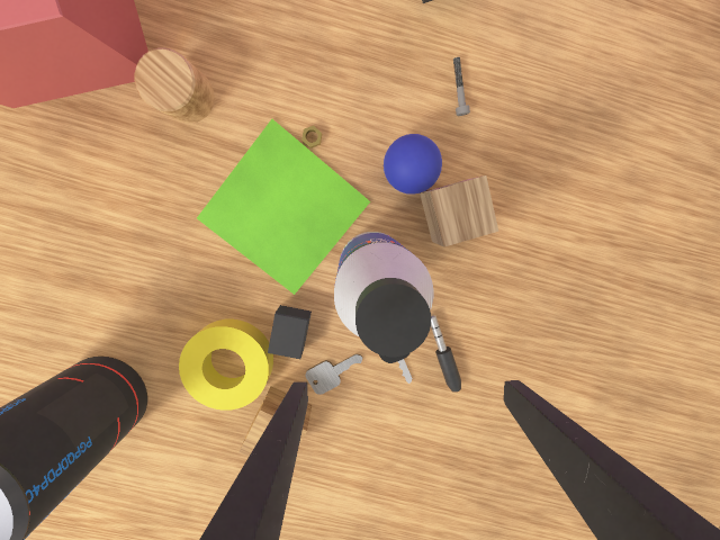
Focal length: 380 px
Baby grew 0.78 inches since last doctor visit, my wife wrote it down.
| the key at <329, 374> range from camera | 12 inches |
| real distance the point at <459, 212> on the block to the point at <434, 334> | 3.9 inches |
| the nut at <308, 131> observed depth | 10.7 inches |
